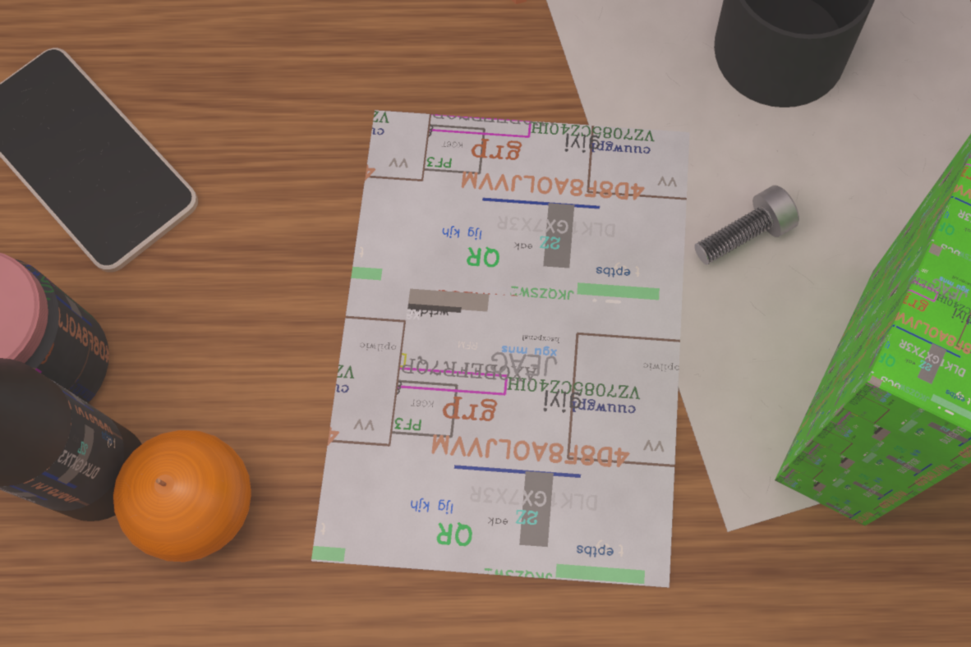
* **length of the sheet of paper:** 0.3 m
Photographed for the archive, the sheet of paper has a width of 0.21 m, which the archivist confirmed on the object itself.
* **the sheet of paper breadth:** 0.21 m
